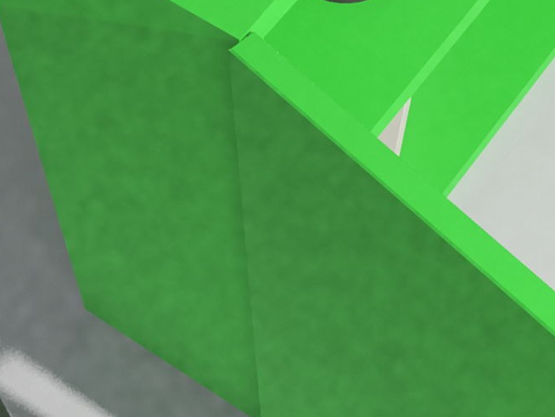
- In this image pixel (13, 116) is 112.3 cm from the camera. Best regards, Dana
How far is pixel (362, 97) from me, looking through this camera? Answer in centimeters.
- around 86.1 cm
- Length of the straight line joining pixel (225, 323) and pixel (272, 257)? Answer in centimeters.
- around 14.9 cm
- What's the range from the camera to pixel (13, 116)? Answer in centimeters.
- 112.3 cm
